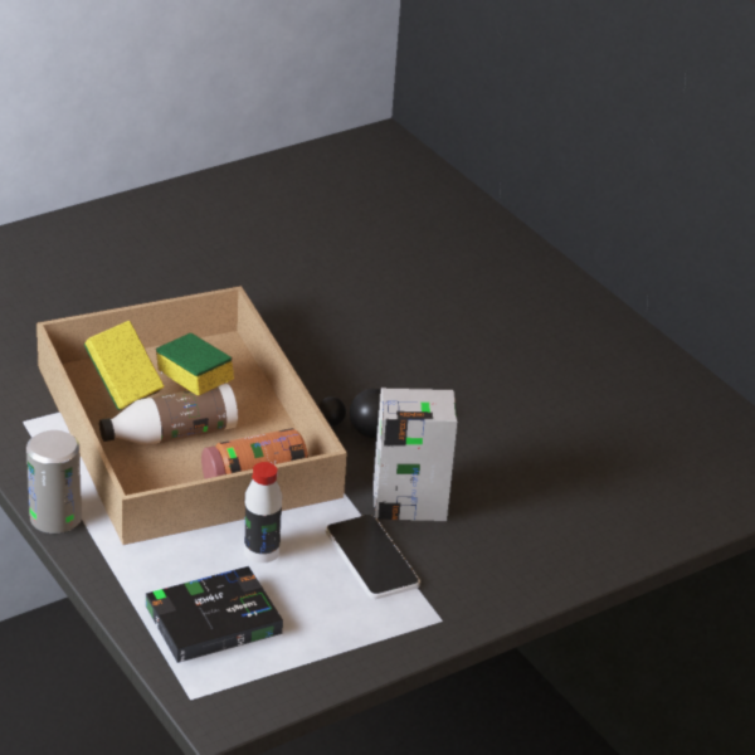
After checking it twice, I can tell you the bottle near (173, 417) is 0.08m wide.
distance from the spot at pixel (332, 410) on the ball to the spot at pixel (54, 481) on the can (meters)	0.57
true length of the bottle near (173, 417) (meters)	0.25
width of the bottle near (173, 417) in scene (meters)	0.08
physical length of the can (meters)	0.18
